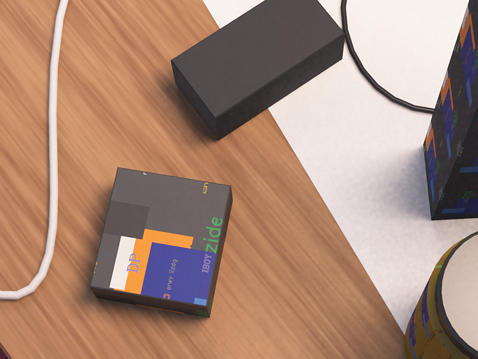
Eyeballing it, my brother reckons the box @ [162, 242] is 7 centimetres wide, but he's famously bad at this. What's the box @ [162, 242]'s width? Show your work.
Distance from the camera ≈ 70.2 cm
Edges: (103, 229), (222, 253)
Size in the image = sqrt((222 - 103)^2 + (253 - 229)^2) = 121 px
Focal length ≈ 1120 px
Actual size = distance from the camera * size in the image / focal length = 70.2 * 121 / 1120 = 7.6 cm
